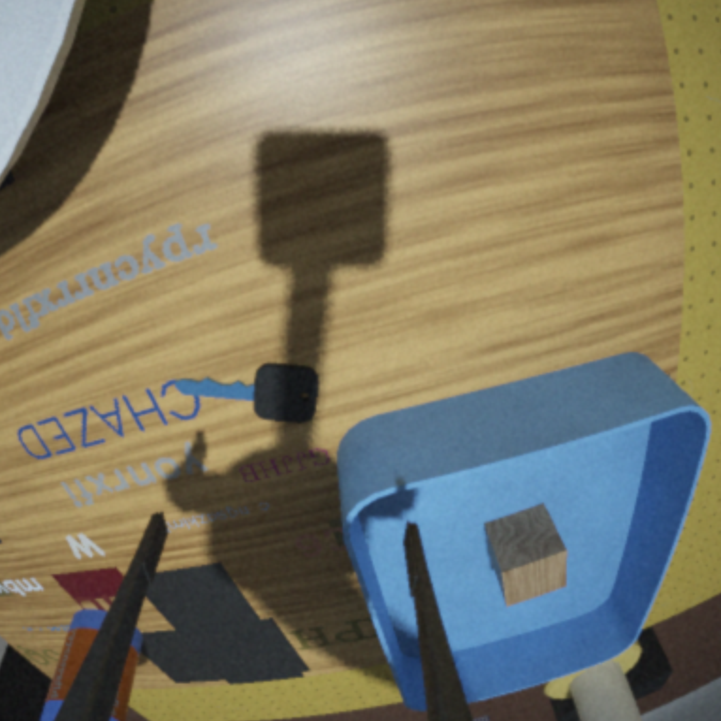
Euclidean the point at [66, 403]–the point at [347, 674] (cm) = 27
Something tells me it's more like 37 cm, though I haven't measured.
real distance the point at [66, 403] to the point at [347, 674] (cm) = 27
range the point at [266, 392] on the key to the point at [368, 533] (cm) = 9
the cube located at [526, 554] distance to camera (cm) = 21
